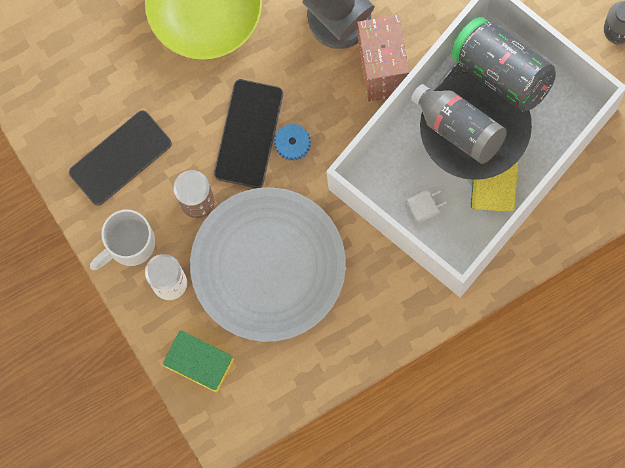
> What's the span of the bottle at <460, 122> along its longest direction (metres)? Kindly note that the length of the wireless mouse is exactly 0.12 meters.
0.15 meters
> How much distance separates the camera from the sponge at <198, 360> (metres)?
4.31 meters
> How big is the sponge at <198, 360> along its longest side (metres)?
0.09 meters
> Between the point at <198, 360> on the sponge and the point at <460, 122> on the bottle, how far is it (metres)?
0.53 meters
